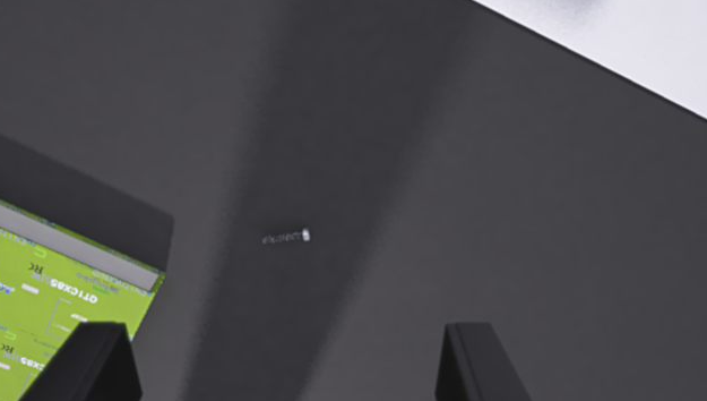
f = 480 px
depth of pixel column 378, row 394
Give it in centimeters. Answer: It's roughly 26.9 centimetres from the lens.
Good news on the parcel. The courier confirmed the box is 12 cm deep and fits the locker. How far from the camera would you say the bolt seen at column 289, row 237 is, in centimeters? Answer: The camera is 21.8 centimetres from the bolt seen at column 289, row 237.
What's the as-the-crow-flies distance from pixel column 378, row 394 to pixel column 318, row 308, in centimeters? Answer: About 6.8 centimetres, straight-line.
